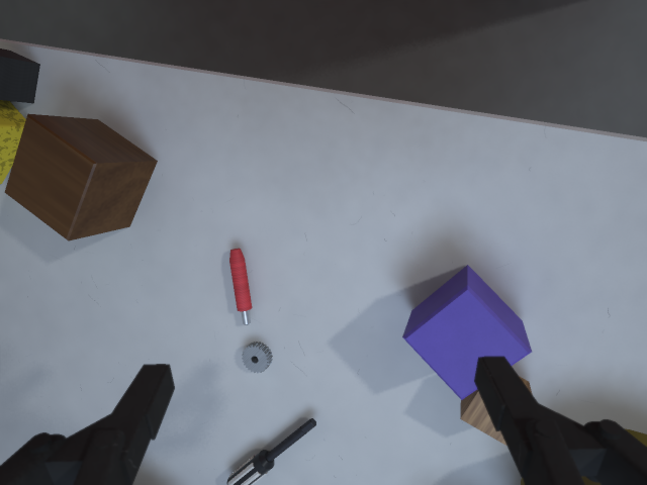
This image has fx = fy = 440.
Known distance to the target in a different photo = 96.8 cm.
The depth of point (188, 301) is 31.9 cm.
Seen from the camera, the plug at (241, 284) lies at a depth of 29.2 cm.
